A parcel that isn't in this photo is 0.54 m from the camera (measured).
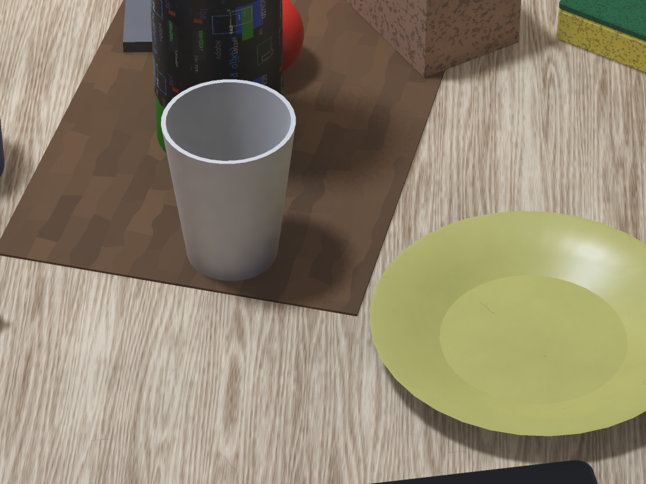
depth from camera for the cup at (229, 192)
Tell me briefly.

Around 1.77 m.

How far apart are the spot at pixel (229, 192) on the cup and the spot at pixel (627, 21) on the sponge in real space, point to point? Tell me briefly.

approx 0.37 m

